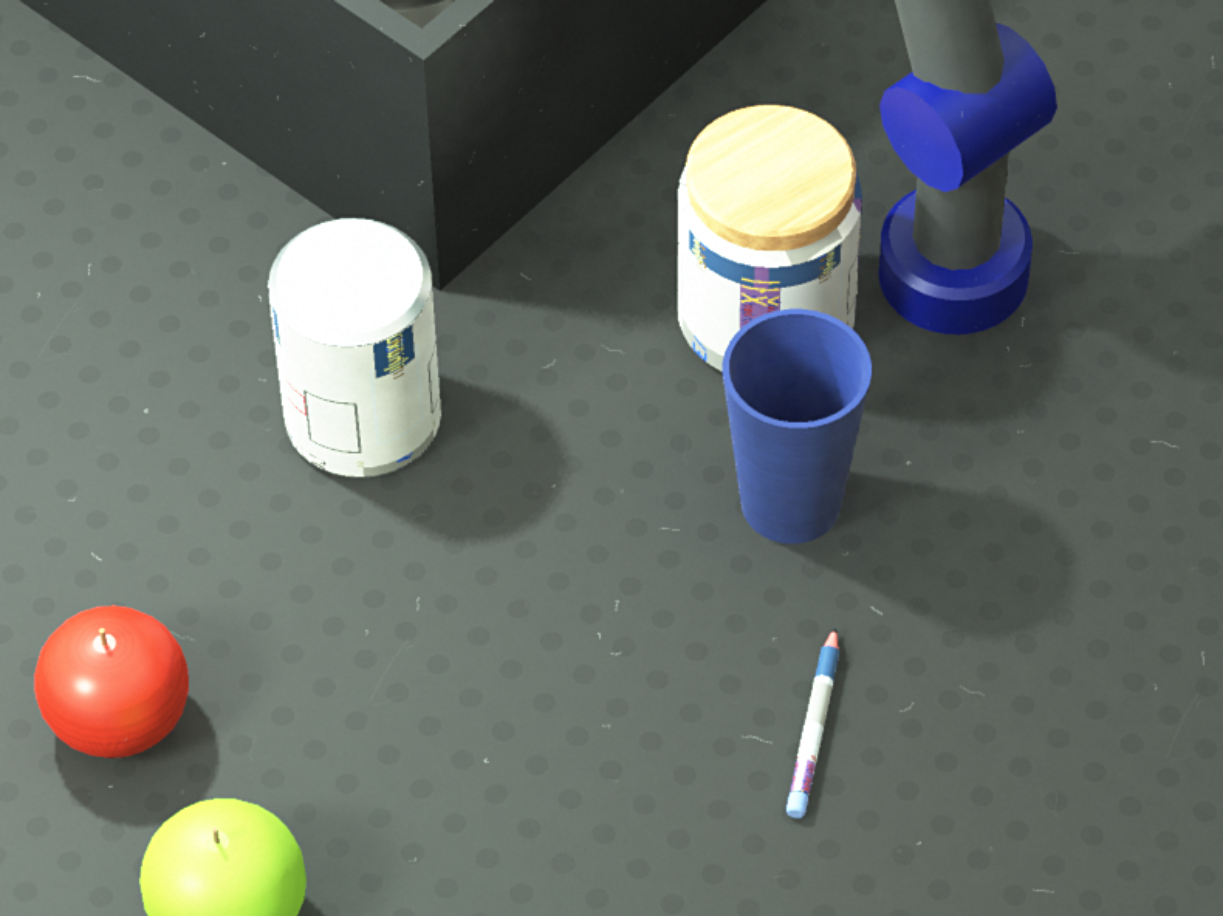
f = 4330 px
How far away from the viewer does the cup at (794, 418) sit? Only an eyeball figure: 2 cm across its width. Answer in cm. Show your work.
Real span ≈ 5.7 cm
Edge pixels: (731, 426), (858, 426)
Span in pixels = 858 - 731 = 127 px
Distance = focal length × real span / span in pixels = 4330 × 5.7 / 127 = 194.3 cm
